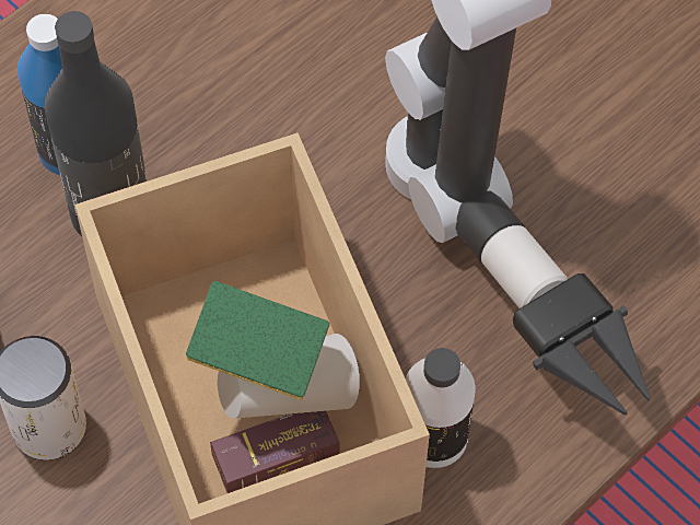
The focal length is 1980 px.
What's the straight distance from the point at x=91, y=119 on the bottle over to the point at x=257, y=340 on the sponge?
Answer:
0.2 meters
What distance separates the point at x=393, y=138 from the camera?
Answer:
1.9 meters
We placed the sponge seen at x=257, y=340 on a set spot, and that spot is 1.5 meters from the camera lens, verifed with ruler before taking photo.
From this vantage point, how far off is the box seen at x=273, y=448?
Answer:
1.6 meters
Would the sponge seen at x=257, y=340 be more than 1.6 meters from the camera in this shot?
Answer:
No
